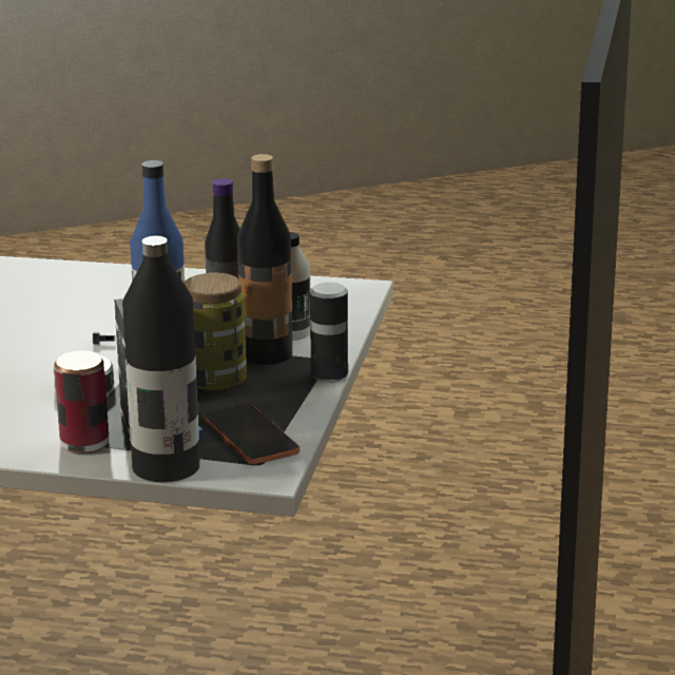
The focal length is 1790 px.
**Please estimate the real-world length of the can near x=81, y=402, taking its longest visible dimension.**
0.13 m

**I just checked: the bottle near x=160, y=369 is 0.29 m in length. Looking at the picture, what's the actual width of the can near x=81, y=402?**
0.06 m

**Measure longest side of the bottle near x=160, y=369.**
0.29 m

